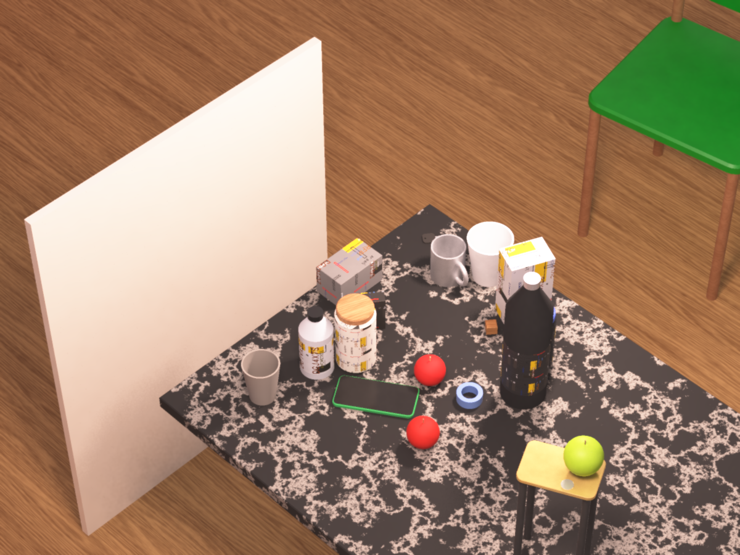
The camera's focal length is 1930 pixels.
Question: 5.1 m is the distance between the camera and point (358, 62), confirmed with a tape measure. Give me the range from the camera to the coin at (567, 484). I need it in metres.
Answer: Roughly 2.95 m.

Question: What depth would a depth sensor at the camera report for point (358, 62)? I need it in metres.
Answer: 5.1 m.

